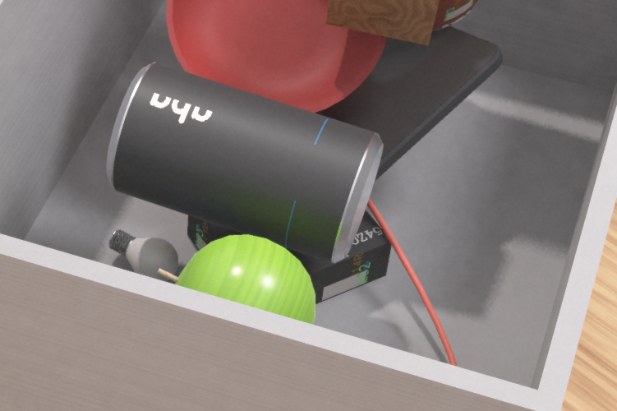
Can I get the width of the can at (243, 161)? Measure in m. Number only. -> 0.065
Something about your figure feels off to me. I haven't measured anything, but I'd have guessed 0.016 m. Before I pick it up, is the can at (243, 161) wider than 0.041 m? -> yes
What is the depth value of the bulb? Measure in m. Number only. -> 0.848
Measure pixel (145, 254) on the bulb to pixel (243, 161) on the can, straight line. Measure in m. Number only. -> 0.108
